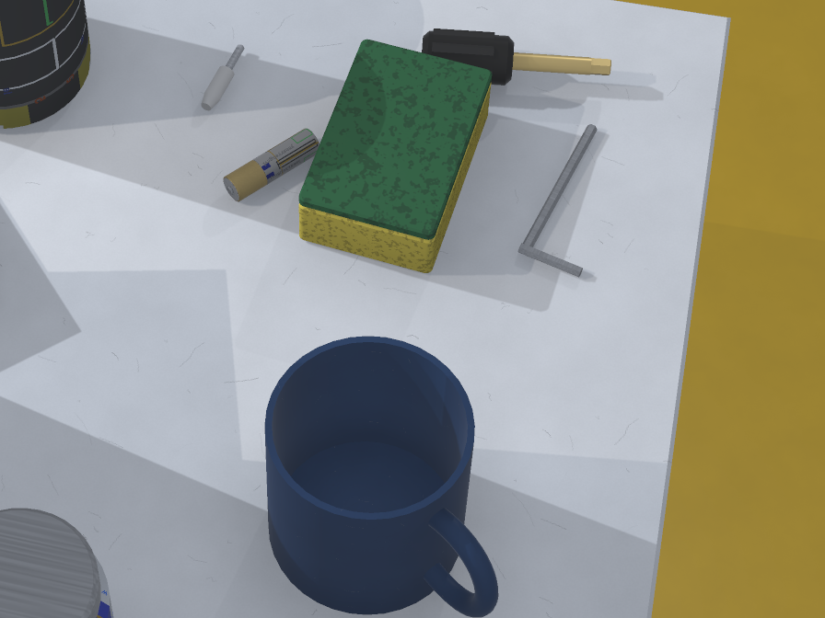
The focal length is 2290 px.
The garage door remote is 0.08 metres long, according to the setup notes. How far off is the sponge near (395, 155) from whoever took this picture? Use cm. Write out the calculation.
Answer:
Real size ≈ 10.9 cm
Opposite edges: (357, 254), (429, 54)
Size in pixels = √((429 − 357)² + (254 − 54)²) = 213 px
Distance = focal length × real size ÷ size in pixels = 2290 × 10.9 ÷ 213 = 117.2 cm
